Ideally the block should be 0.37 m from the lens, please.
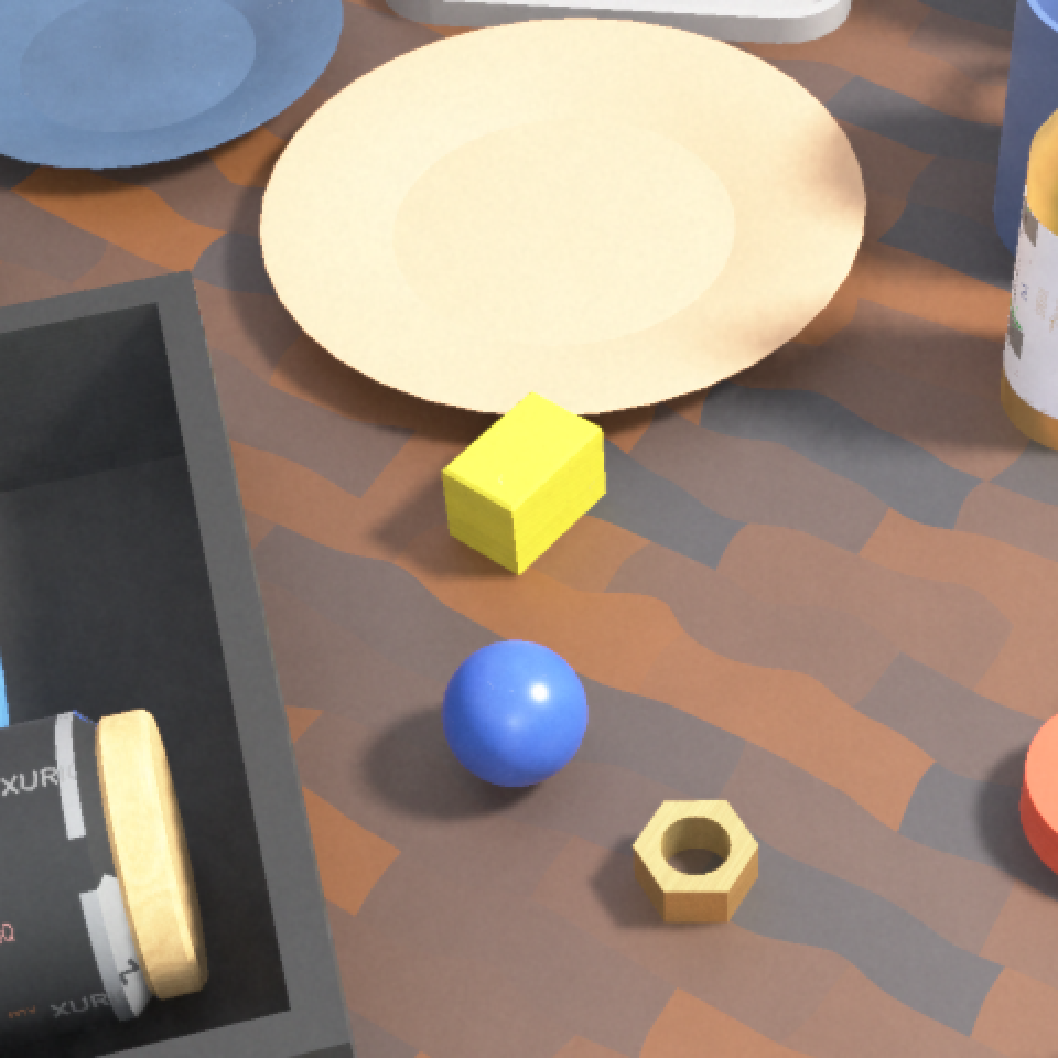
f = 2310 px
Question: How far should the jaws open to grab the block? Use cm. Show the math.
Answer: Depth ≈ 77.4 cm
Endpoints: (484, 437), (567, 525)
Size in the image = sqrt((567 - 484)^2 + (525 - 437)^2) = 121 px
Actual size = depth * size in the image / focal length = 77.4 * 121 / 2310 = 4.1 cm
